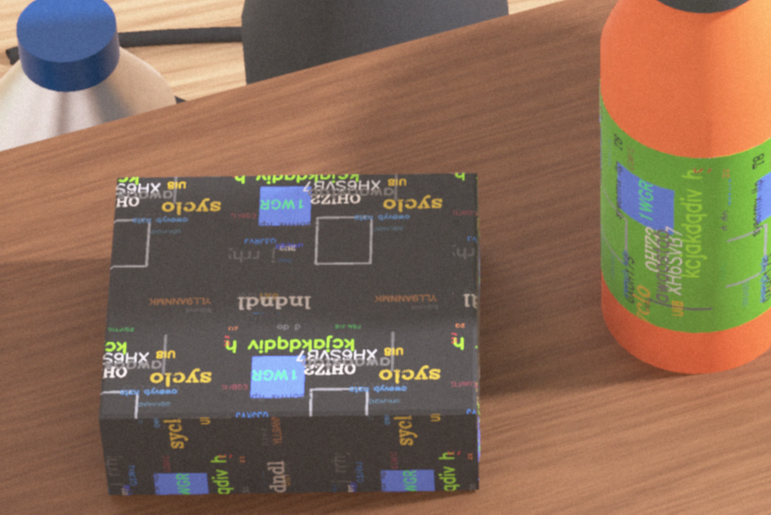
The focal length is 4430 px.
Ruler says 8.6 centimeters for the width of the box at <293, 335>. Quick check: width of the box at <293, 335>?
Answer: 8.6 centimeters.
